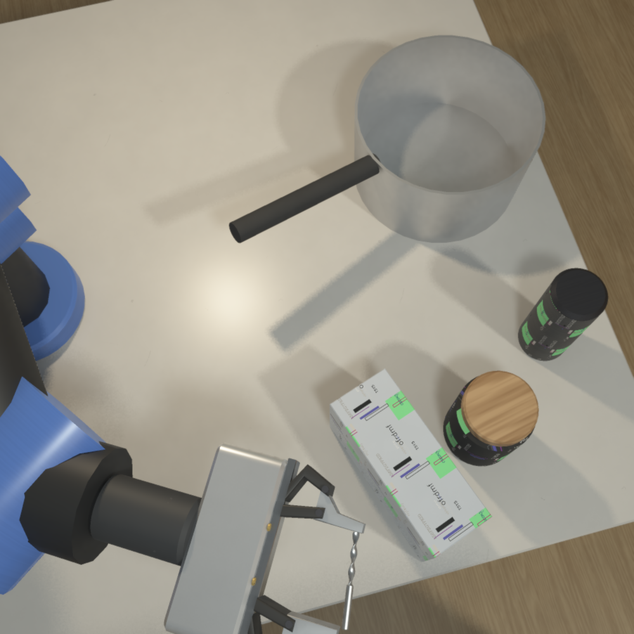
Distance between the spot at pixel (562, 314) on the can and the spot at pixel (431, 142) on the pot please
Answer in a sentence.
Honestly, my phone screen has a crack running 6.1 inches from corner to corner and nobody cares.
A straight line from the spot at pixel (562, 314) on the can to the spot at pixel (431, 142) on the pot would be 12.3 inches long.

